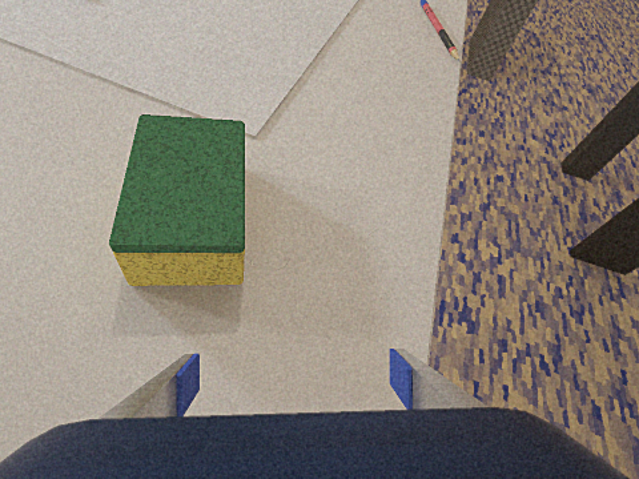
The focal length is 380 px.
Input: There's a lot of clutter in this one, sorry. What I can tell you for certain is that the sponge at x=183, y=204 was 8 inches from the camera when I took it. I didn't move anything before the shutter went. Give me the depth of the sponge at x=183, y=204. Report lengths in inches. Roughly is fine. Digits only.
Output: 8
